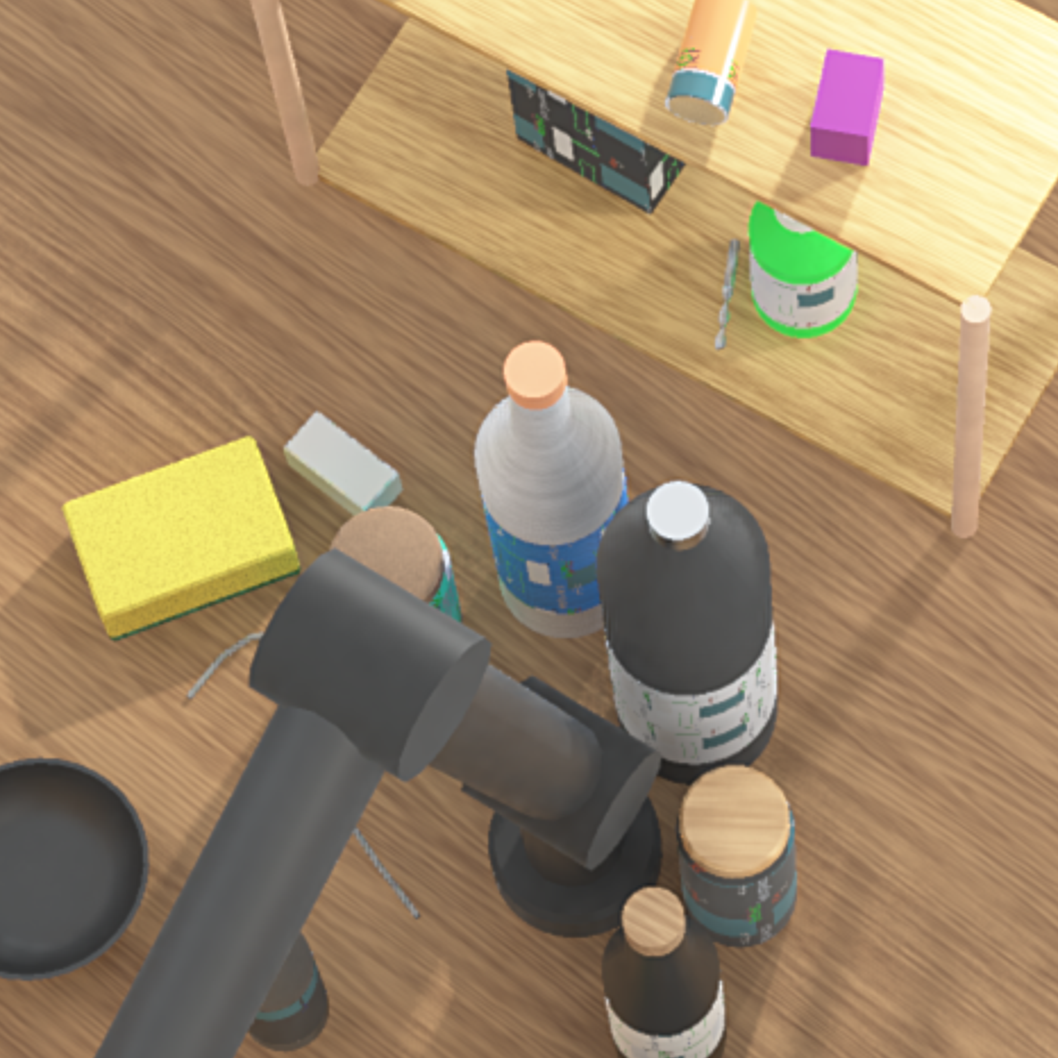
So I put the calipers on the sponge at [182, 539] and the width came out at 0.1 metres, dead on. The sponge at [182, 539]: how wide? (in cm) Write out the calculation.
Real size ≈ 10.0 cm (your figure)
There's nothing to calculate: the width is 10.0 cm.
